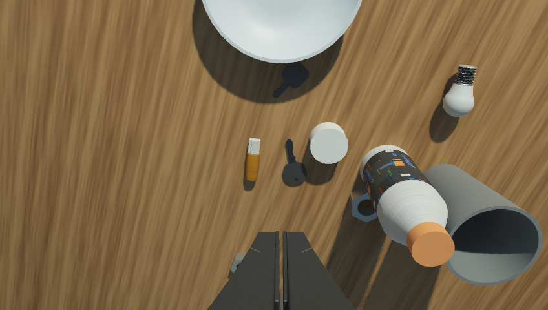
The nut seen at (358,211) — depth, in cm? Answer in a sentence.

The camera is separated from the nut seen at (358,211) by 41 cm.

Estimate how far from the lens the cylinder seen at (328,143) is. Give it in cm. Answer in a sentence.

The camera is separated from the cylinder seen at (328,143) by 37.4 cm.

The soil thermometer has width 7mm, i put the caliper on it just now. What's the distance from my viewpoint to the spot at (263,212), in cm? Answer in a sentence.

Relative to the camera, the spot at (263,212) sits at a depth of 43.2 cm.

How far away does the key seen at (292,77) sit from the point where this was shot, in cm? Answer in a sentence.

The distance between the lens and the key seen at (292,77) is 37.1 cm.

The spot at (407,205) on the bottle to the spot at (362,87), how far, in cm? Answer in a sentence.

The distance from the spot at (407,205) on the bottle to the spot at (362,87) is 13.5 cm.

